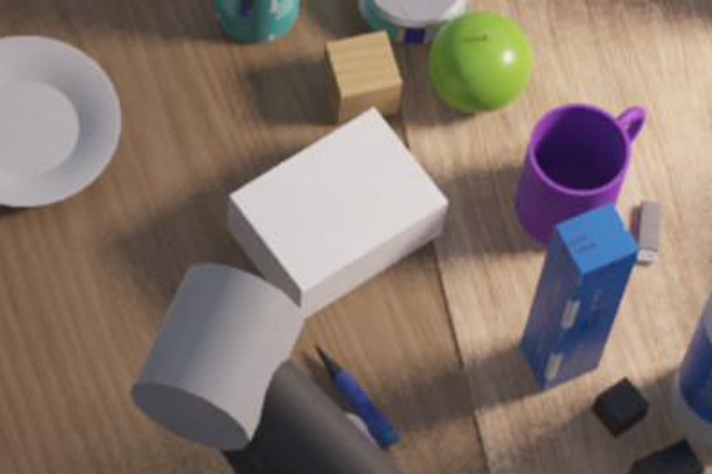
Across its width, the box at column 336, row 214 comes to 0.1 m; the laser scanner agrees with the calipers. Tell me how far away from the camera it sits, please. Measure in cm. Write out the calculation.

Actual size = 10.0 cm, as given
Edge pixels: (256, 263), (417, 163)
Apparent size = √((417 - 256)² + (263 - 163)²) = 190 px
Focal length ≈ 3190 px
Depth = focal length × actual size / apparent size = 3190 × 10.0 / 190 = 167.9 cm
